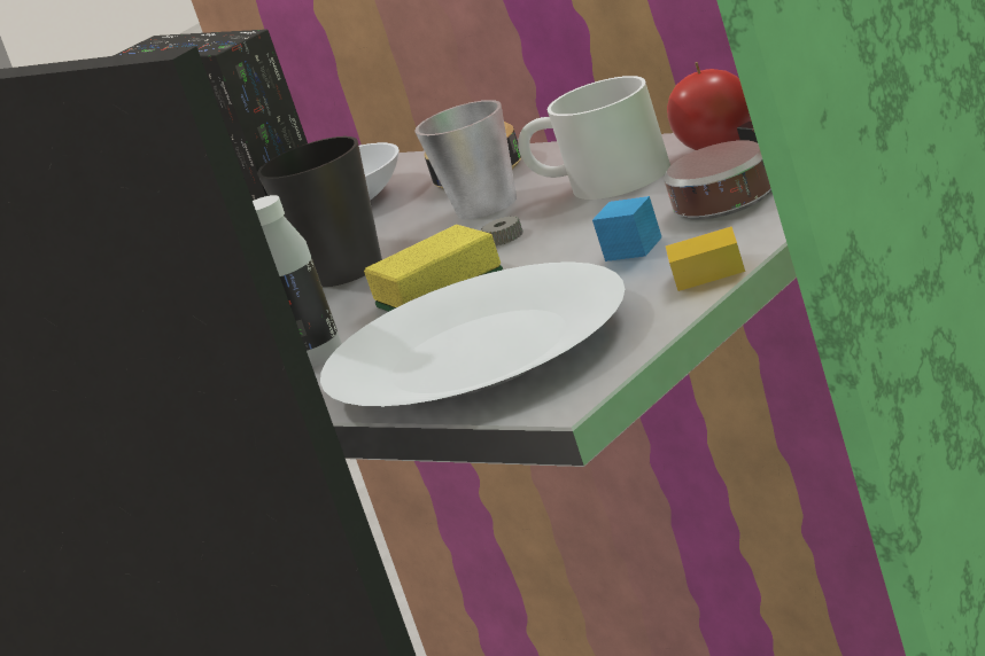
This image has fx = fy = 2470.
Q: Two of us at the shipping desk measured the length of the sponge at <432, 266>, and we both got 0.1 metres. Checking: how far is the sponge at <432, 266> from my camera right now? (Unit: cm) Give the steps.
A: True size ≈ 10.0 cm (given)
Edge pixels: (370, 287), (493, 242)
Apparent size = √((493 - 370)² + (287 - 242)²) = 131 px
Distance = focal length · true size / apparent size = 2470 · 10.0 / 131 = 188.5 cm
